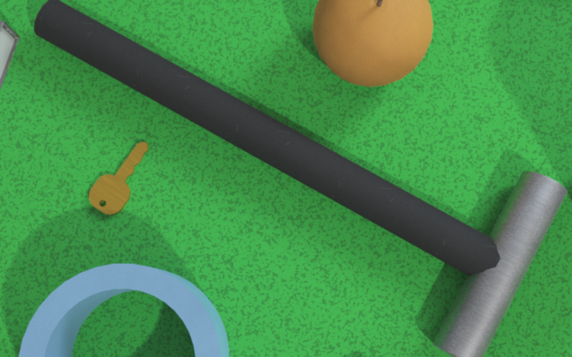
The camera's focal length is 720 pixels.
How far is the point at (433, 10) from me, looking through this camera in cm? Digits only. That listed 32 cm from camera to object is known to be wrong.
43.9
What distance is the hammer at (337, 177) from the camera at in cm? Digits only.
39.7
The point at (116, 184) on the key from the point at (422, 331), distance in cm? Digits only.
19.5
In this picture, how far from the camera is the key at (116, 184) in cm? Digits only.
41.9
